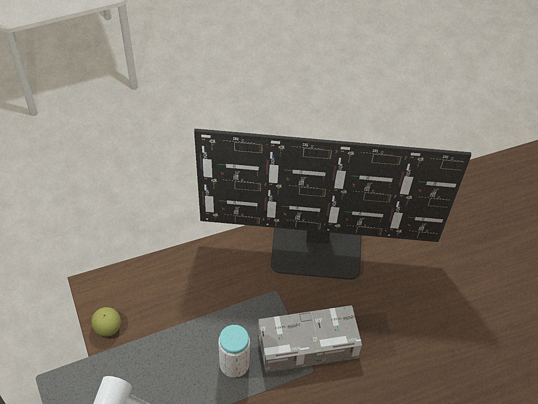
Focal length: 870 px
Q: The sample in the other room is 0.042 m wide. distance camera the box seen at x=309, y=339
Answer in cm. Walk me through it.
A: Actual size ≈ 12.0 cm
Endpoints: (305, 312), (314, 364)
Size in the image = √((314 − 305)² + (364 − 312)²) = 53 px
Distance = focal length × actual size / size in the image = 870 × 12.0 / 53 = 197.0 cm
